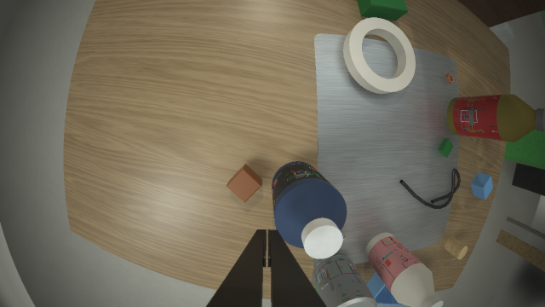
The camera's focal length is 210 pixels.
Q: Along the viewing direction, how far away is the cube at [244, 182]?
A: 10.2 in
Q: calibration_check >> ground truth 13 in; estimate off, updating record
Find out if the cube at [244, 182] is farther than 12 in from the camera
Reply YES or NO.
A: YES
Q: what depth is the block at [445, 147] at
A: 14.1 in
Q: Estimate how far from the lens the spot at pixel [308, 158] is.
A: 14.5 in
